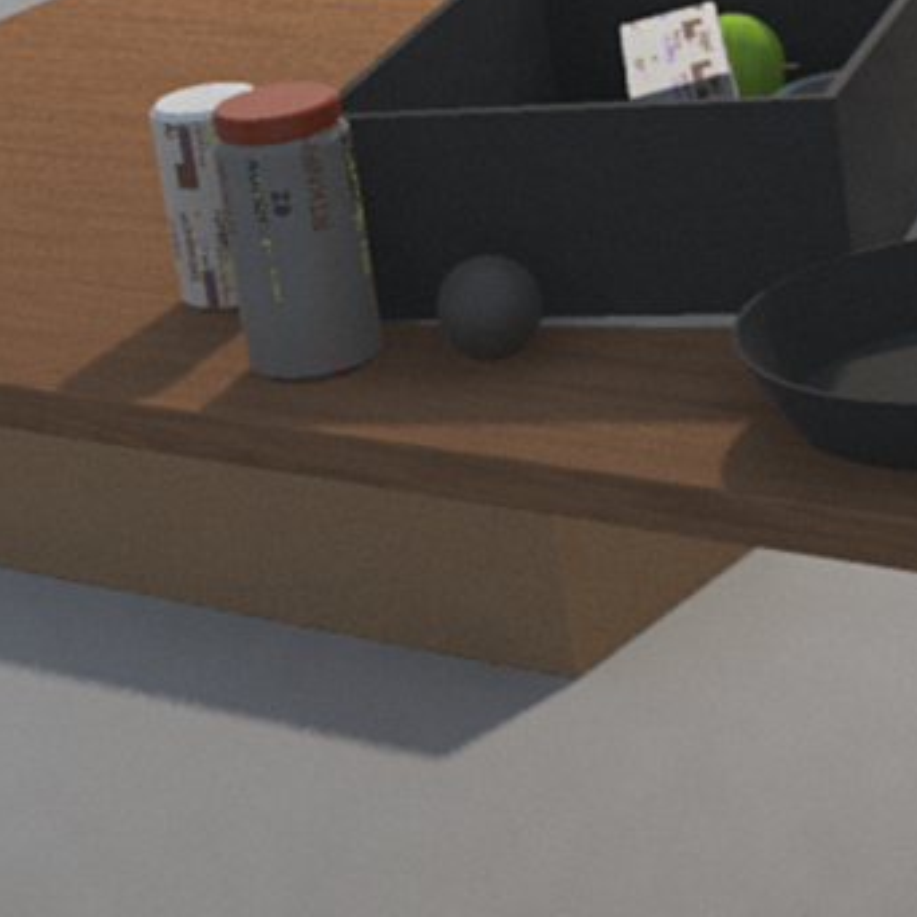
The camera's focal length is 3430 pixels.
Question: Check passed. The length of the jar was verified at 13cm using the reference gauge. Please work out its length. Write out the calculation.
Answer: Physical span: about 13.0 cm (given)
There's nothing to calculate: the length is 13.0 cm.
